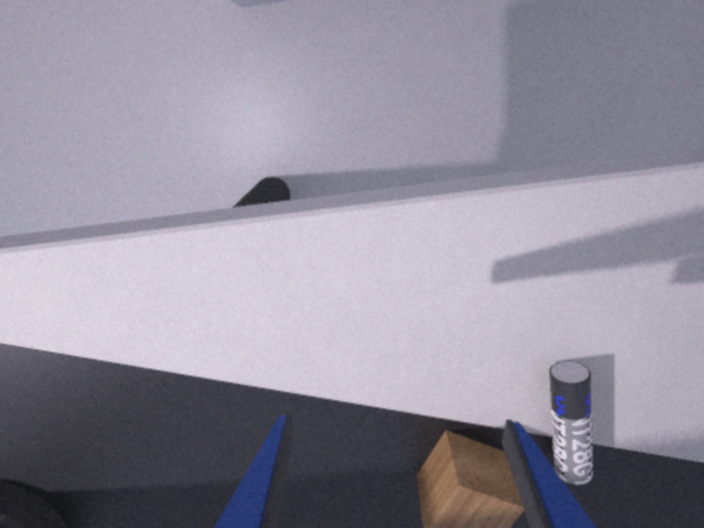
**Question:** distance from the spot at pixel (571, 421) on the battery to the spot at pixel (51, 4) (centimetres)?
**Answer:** 125.7 centimetres

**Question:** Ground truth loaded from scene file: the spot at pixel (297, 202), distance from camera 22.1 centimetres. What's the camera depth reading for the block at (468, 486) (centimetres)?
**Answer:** 21.4 centimetres

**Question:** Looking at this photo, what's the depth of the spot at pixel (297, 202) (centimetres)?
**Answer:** 22.1 centimetres

